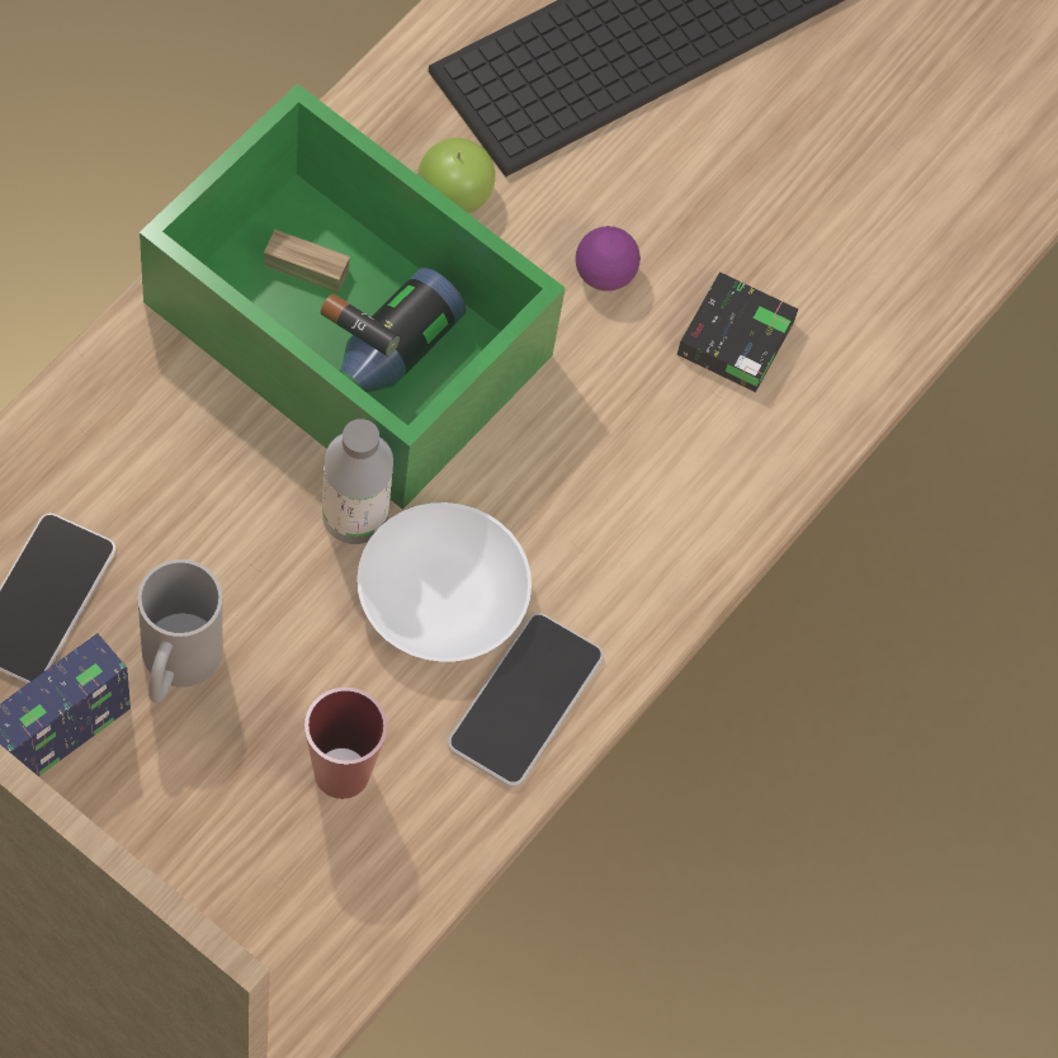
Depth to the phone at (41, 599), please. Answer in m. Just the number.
2.62
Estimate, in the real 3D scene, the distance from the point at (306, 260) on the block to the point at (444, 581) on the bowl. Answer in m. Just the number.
0.32
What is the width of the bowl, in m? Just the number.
0.14
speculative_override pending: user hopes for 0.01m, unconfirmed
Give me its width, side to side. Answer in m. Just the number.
0.14
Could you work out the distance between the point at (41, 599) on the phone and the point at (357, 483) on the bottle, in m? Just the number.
0.29
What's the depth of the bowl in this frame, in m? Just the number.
2.64
